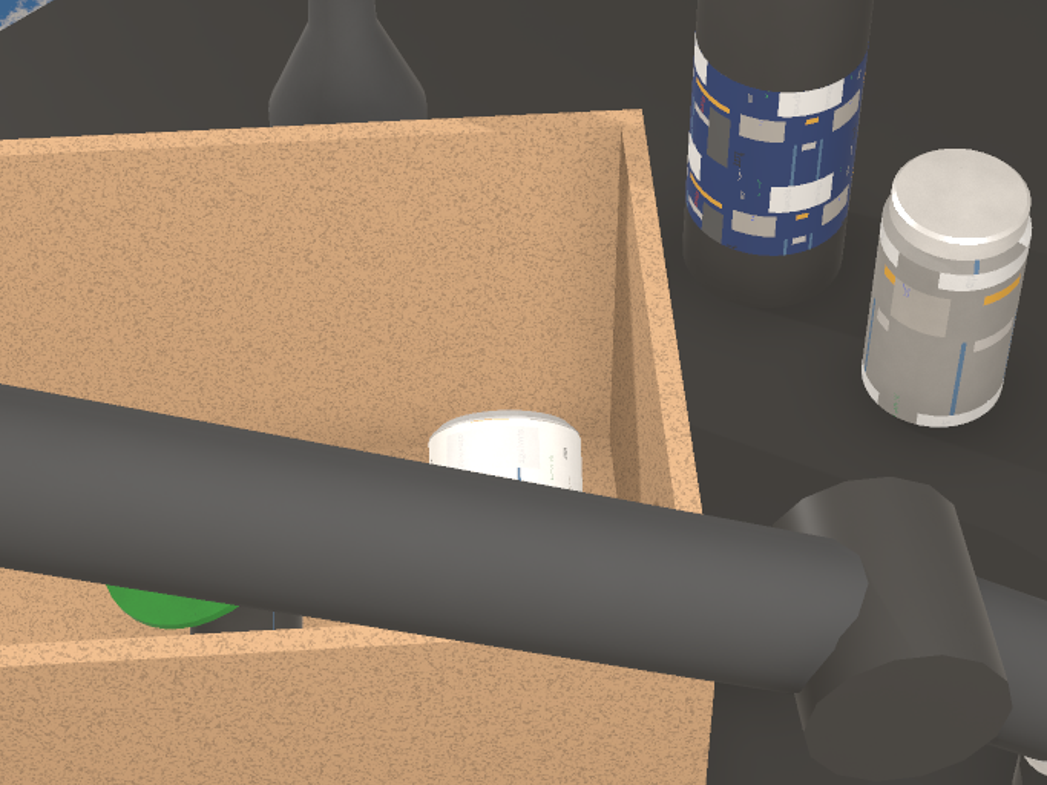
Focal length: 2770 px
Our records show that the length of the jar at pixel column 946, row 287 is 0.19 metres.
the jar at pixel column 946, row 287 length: 0.19 metres
